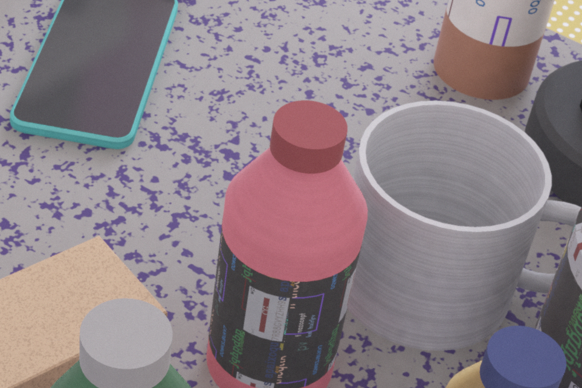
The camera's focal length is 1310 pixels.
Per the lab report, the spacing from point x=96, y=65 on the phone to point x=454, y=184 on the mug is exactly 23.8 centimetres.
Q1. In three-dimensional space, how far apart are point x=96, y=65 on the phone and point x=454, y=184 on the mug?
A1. 23.8 centimetres

